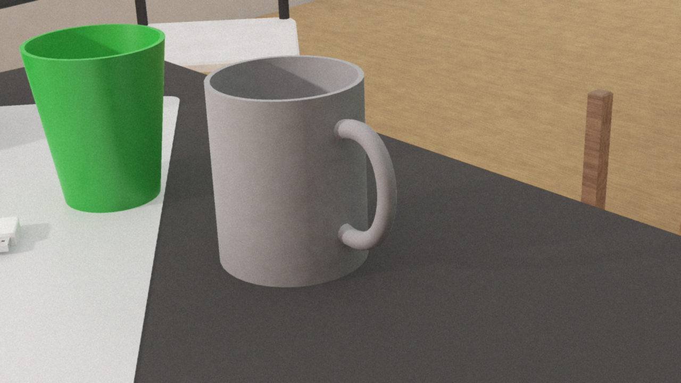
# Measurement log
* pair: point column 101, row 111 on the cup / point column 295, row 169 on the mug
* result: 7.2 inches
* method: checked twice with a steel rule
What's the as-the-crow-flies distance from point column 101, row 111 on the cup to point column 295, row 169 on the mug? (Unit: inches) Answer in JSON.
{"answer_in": 7.2}
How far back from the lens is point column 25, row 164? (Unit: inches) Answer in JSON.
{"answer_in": 34.1}
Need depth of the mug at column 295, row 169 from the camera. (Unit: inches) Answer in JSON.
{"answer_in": 24.4}
